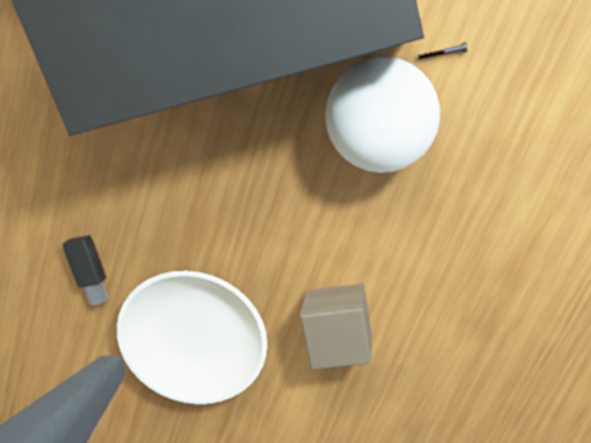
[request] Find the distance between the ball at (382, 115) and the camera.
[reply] Roughly 31.7 cm
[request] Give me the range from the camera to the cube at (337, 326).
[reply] Roughly 38.7 cm
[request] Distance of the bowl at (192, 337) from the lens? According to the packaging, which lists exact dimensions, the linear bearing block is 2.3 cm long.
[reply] Roughly 44.7 cm
